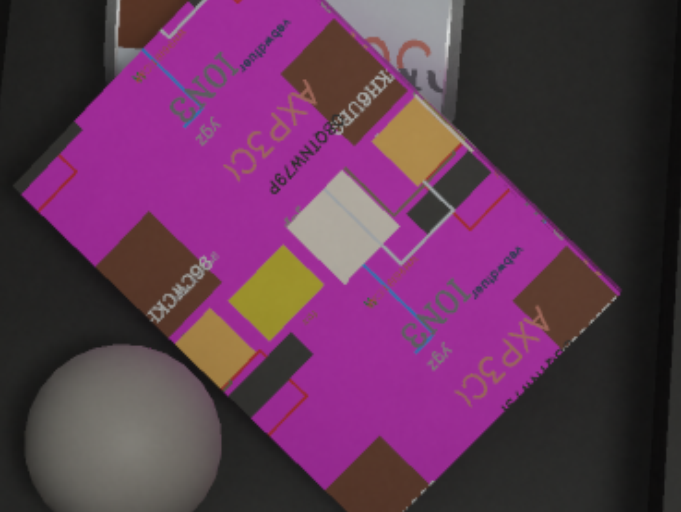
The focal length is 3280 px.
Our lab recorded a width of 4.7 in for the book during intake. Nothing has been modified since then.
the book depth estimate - 43.9 in
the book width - 4.7 in
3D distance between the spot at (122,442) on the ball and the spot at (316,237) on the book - 3.9 in
